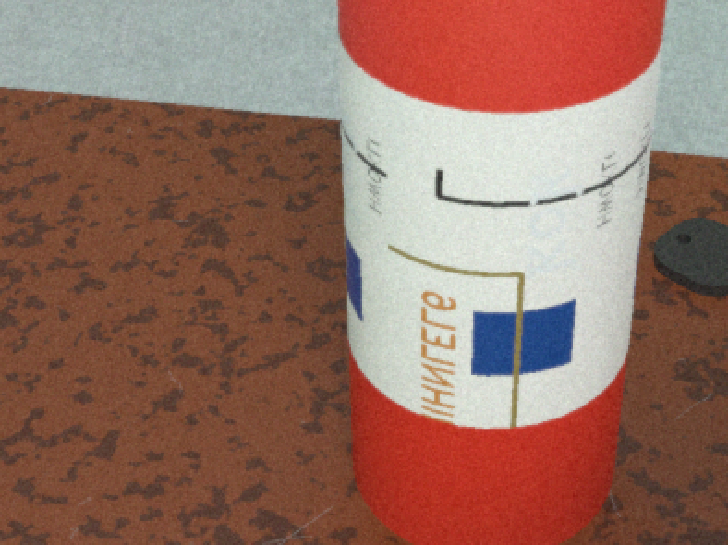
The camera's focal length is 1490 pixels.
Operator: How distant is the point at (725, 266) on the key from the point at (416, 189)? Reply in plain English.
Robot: approx 15.1 centimeters
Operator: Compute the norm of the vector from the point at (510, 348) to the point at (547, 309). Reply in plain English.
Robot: I'd say 1.1 centimeters.
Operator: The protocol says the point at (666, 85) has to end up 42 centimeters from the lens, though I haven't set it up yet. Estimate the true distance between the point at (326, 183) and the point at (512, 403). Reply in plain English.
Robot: It comes to 14.8 centimeters.
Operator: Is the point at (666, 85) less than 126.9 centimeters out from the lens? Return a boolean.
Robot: False
